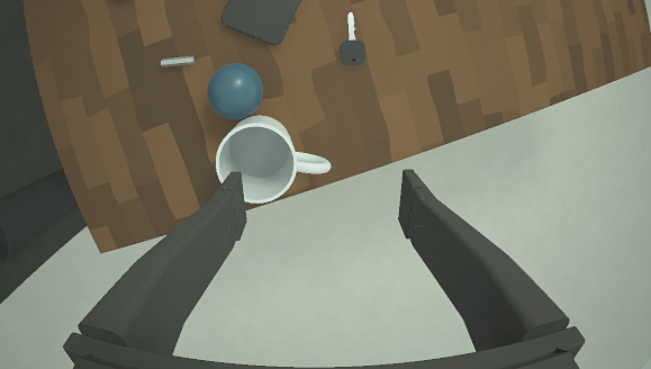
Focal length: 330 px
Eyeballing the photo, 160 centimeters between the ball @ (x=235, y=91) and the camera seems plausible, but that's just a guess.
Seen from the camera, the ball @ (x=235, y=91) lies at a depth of 29 centimeters.
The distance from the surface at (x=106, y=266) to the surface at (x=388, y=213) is 110 centimeters.
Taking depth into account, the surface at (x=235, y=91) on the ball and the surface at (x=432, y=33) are 24 centimeters apart.
